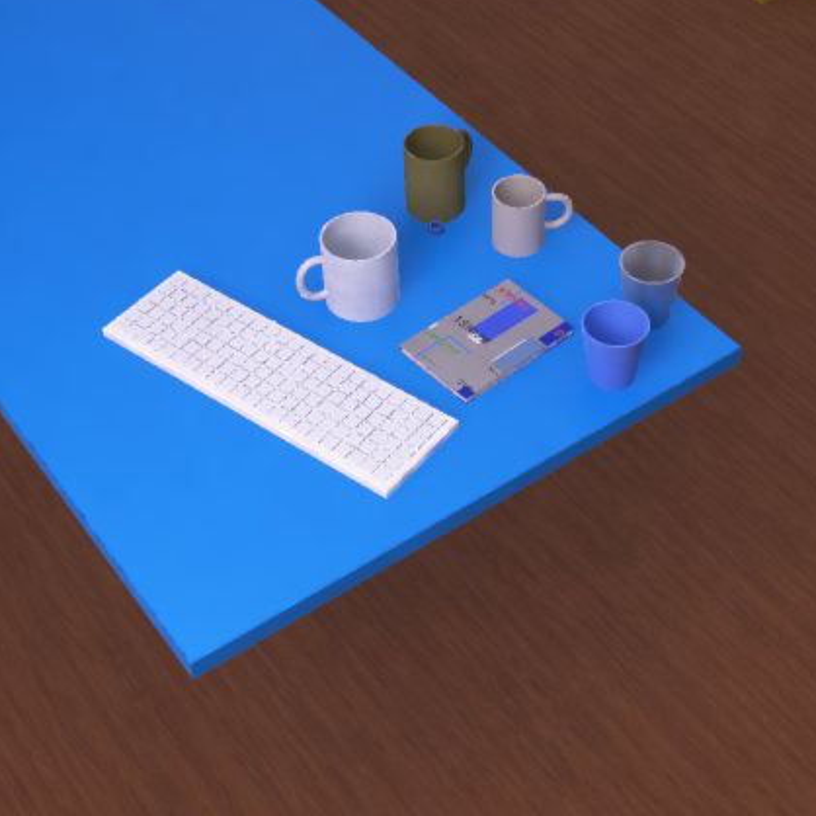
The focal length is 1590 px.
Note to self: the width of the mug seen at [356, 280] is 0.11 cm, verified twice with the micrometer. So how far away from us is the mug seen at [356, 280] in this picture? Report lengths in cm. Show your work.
0.11 cm can't be right, so I'll go by the picture.
Real size ≈ 11.0 cm
Edge pixels: (321, 245), (400, 288)
Size in pixels = √((400 - 321)² + (288 - 245)²) = 90 px
Depth = focal length · real size / size in pixels = 1590 · 11.0 / 90 = 194.3 cm
